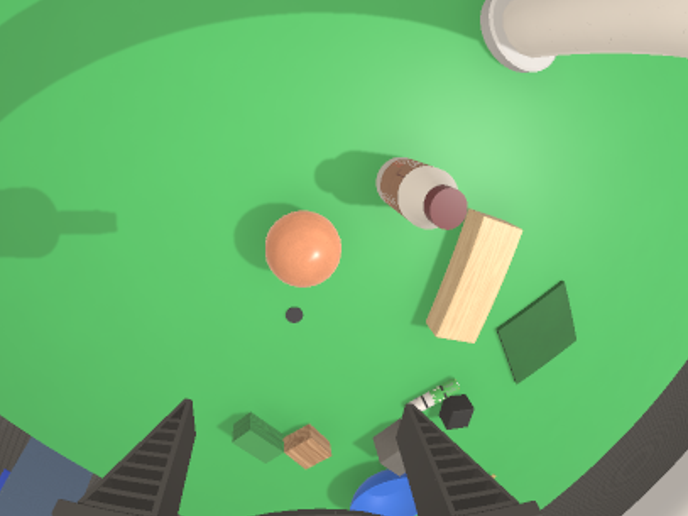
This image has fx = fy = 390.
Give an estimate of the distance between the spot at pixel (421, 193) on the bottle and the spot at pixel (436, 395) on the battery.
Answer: About 11 inches.
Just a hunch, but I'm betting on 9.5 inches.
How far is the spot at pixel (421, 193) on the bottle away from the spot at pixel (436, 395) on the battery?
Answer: About 11 inches.
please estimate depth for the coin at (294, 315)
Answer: About 15.7 inches.
